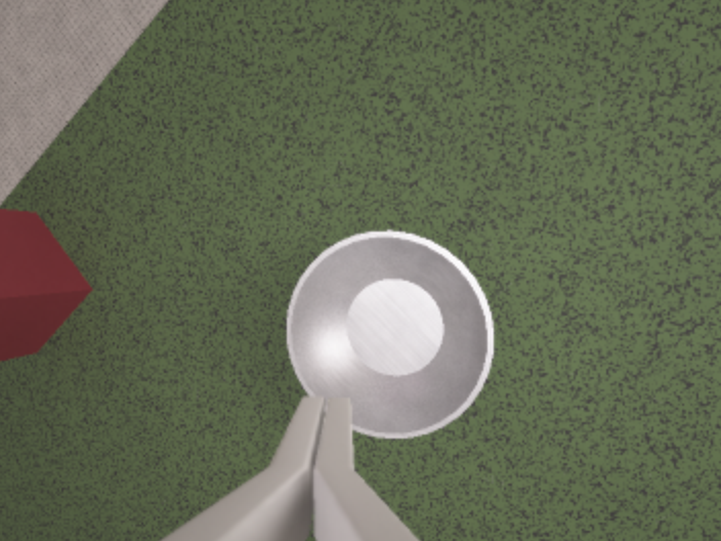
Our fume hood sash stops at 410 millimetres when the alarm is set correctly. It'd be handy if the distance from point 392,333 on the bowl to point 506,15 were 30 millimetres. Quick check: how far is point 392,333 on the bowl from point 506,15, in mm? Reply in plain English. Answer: The straight-line distance between point 392,333 on the bowl and point 506,15 is 182 millimetres.
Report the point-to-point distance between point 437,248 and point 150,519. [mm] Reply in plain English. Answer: A string stretched from point 437,248 to point 150,519 would measure 319 millimetres.
